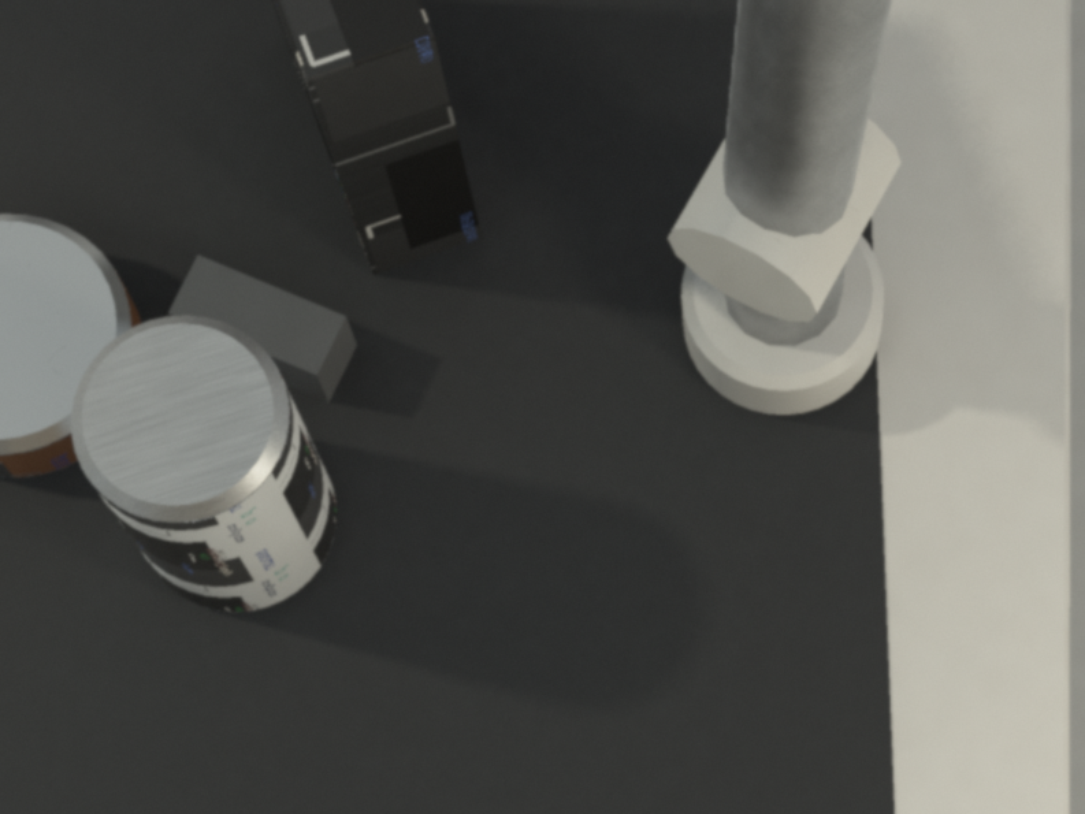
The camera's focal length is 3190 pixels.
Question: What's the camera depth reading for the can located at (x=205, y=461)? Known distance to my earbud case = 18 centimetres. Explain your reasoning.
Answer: Physical span ≈ 6.3 cm
Edge pixels: (120, 521), (294, 405)
Span in the image = √((294 − 120)² + (521 − 405)²) = 209 px
Depth = focal length × physical span ÷ span in the image = 3190 × 6.3 ÷ 209 = 96.2 cm
